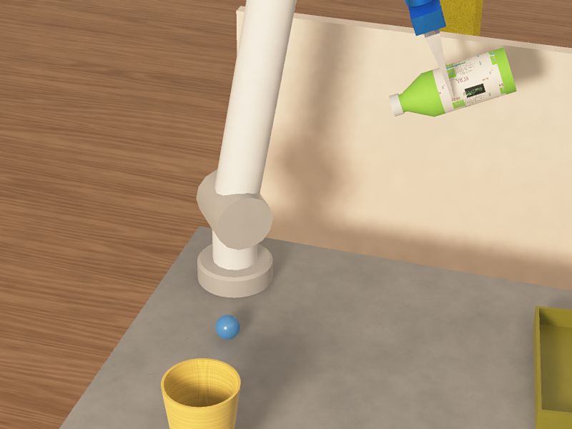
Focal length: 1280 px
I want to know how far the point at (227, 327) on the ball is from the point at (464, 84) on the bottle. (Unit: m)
0.46 m.
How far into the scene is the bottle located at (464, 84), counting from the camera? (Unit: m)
1.74 m.
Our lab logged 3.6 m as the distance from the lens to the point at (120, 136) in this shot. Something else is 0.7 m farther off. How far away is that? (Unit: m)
4.3 m.
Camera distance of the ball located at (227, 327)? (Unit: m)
1.64 m.
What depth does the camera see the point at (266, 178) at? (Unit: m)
2.08 m.
